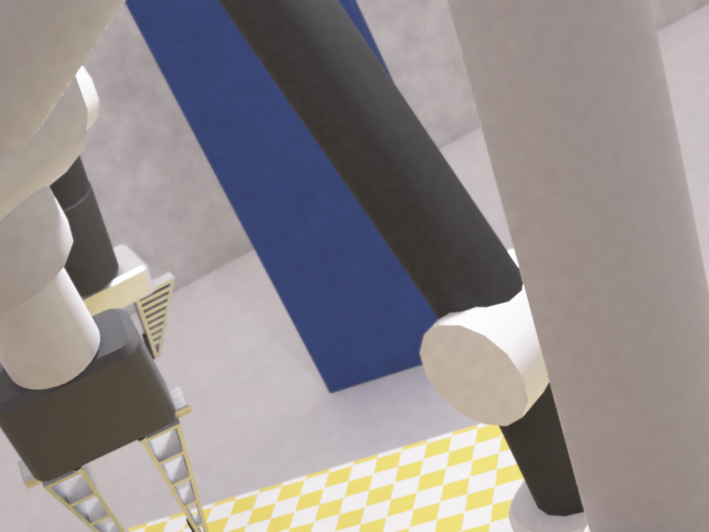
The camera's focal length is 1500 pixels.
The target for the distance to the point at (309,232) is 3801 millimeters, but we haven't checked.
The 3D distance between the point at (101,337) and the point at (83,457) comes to 63 millimeters.
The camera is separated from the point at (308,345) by 2848 millimeters.
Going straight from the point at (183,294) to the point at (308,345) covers 948 millimeters.
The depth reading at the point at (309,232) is 2736 millimeters.
